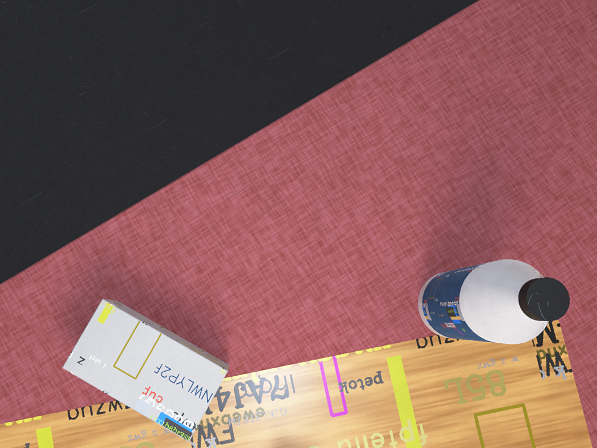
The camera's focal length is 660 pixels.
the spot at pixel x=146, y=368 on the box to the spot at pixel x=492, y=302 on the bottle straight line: 29 cm
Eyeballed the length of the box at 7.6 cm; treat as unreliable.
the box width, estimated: 7.3 cm
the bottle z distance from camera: 49.3 cm
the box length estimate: 12.7 cm
